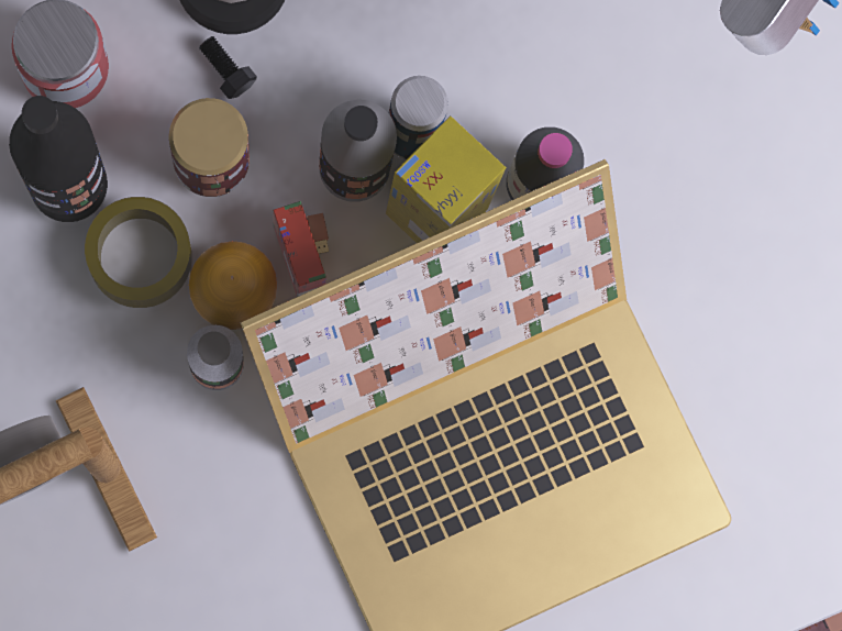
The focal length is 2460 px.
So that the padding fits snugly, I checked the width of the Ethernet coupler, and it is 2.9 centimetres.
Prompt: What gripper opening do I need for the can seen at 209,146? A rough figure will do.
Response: I'd estimate 7 centimetres.

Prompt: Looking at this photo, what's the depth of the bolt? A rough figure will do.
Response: 239 centimetres or so.

